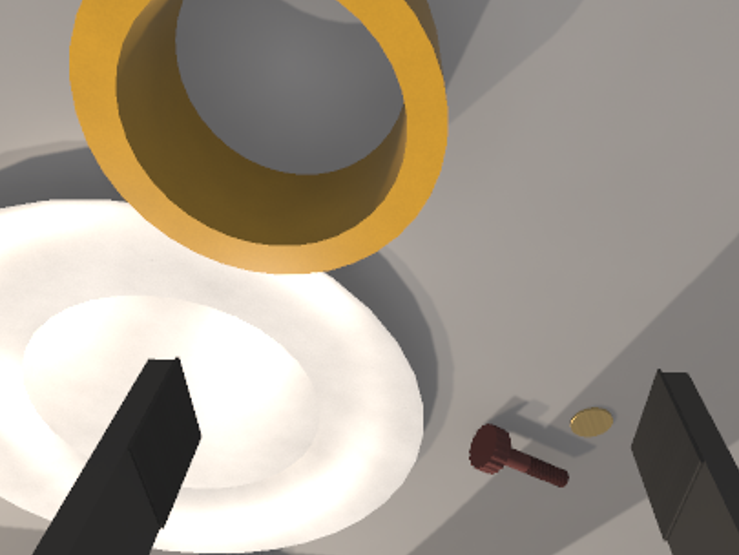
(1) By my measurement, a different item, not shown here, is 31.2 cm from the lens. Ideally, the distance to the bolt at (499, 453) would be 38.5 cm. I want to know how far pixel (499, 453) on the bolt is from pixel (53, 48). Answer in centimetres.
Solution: Approximately 24.6 cm.
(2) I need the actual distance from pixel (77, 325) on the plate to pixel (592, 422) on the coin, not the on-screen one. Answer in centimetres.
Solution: I'd say 25.1 cm.
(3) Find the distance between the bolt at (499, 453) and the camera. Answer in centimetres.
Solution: About 28.3 cm from the camera.
